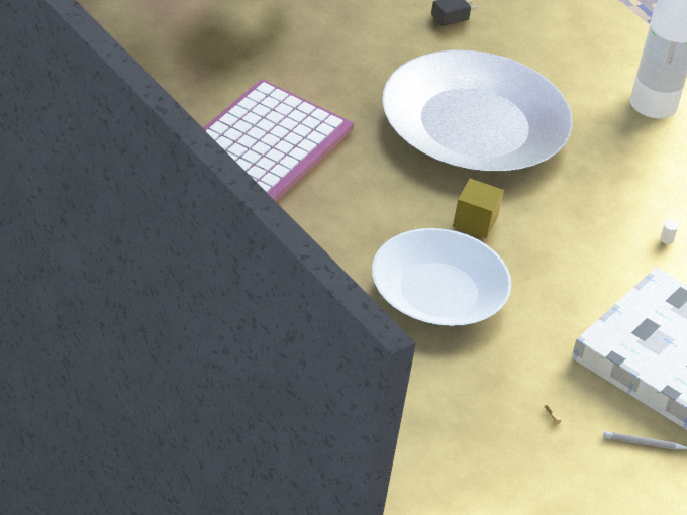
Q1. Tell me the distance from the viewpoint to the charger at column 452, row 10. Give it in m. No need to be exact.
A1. 2.4 metres

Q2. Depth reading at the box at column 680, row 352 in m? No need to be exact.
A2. 2 metres

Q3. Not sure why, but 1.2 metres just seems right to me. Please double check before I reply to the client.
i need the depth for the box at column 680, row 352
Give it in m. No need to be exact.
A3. 2 metres

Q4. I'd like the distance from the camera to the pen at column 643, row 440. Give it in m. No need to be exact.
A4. 1.9 metres

